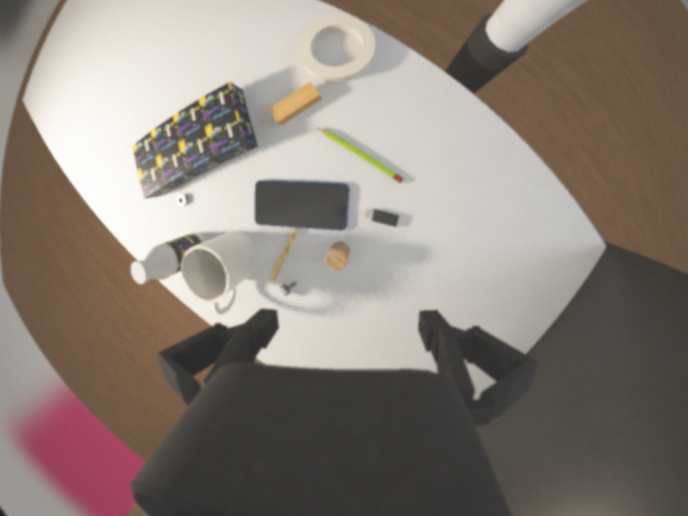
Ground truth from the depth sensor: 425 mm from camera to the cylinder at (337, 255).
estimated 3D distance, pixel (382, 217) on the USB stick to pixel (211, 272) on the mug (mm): 332
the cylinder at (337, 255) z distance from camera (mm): 425
